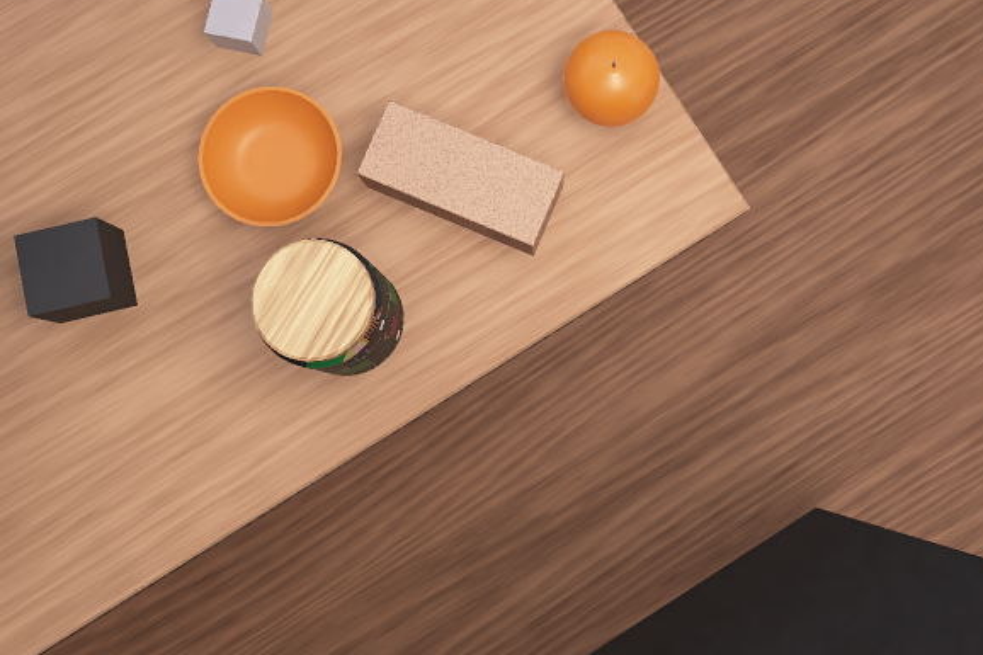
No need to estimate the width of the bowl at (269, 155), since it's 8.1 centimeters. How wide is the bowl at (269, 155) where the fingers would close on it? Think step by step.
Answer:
Physical size = 8.1 cm (as stated)
So the width is 8.1 cm.
